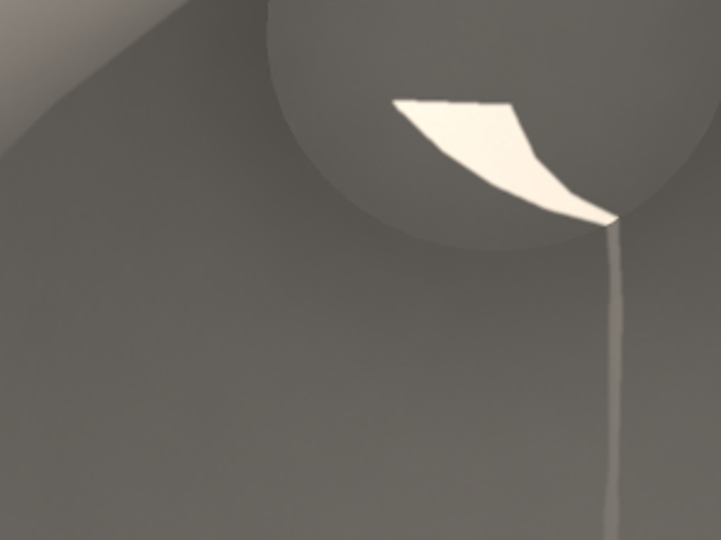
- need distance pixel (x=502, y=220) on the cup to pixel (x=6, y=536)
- 0.076 m
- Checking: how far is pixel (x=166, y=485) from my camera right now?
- 0.096 m
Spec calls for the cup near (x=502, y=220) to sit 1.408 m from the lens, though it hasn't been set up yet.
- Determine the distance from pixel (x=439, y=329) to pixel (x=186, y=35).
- 0.048 m
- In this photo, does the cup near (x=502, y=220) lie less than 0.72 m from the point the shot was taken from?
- yes
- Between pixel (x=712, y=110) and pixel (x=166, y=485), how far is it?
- 0.077 m
